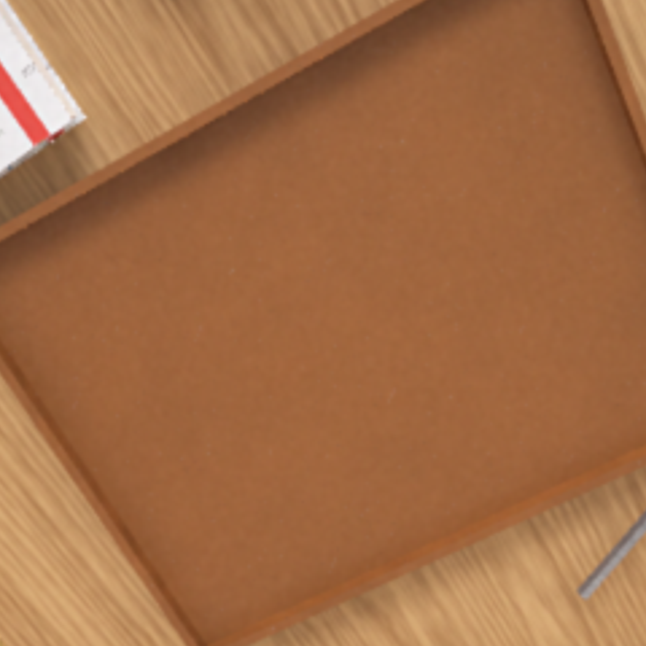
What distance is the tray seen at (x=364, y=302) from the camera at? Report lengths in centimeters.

39.3

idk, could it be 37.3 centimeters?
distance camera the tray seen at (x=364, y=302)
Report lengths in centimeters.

39.3

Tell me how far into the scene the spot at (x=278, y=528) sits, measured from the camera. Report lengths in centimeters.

41.7

